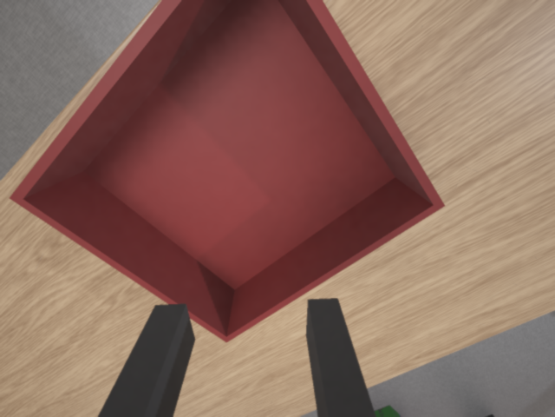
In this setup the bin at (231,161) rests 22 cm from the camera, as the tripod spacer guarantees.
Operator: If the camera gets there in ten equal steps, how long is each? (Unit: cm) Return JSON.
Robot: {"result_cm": 2.2}
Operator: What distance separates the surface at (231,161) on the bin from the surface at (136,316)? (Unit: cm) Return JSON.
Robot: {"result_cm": 24}
